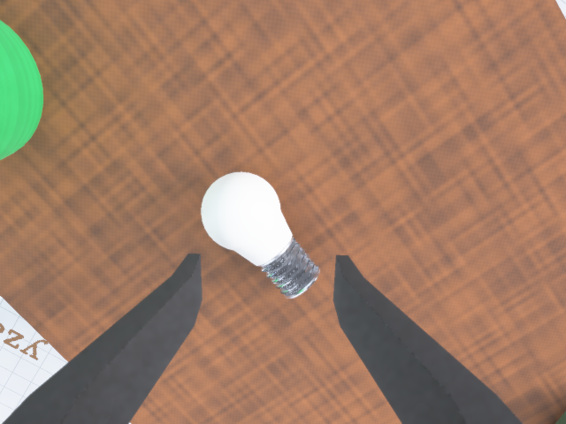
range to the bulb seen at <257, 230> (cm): 14.2
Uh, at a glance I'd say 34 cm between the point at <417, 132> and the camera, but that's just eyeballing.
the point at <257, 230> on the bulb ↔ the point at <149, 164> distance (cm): 5.2
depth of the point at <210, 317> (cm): 17.9
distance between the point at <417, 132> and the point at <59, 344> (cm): 16.7
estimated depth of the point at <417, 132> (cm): 15.7
